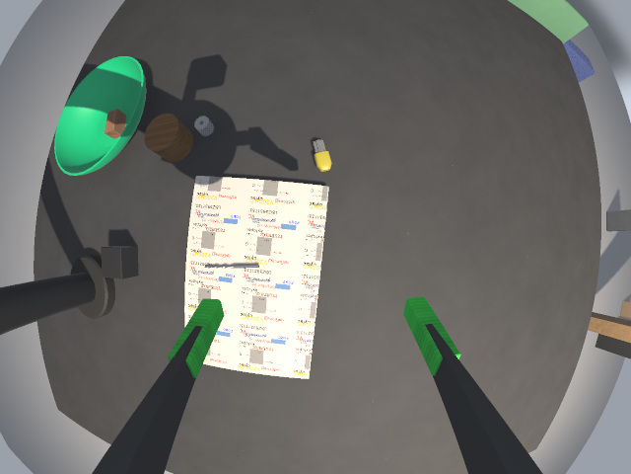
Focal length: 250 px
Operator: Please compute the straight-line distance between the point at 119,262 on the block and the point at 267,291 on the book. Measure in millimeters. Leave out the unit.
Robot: 180
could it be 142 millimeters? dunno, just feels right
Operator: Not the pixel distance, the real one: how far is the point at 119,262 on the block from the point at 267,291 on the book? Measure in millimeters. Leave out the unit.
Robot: 180
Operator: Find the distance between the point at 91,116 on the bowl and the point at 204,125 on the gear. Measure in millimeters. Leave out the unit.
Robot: 232
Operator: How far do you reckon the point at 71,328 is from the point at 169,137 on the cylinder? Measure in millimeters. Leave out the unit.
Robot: 355
